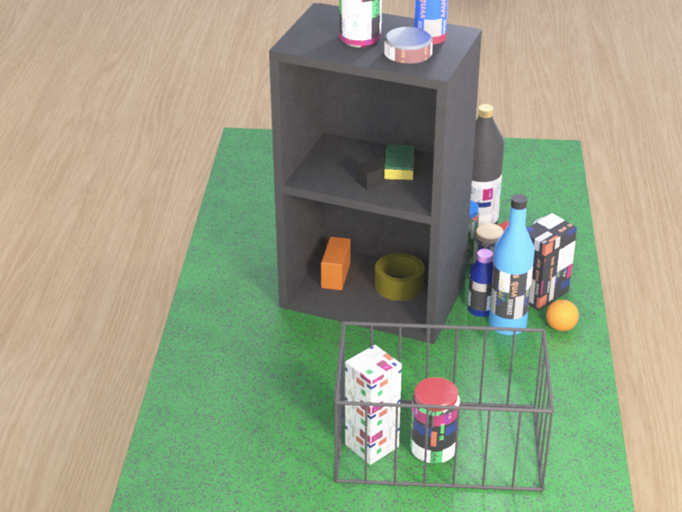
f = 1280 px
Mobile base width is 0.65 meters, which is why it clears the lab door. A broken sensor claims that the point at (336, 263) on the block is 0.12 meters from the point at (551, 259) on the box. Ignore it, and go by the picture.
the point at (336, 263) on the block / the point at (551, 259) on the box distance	0.43 meters
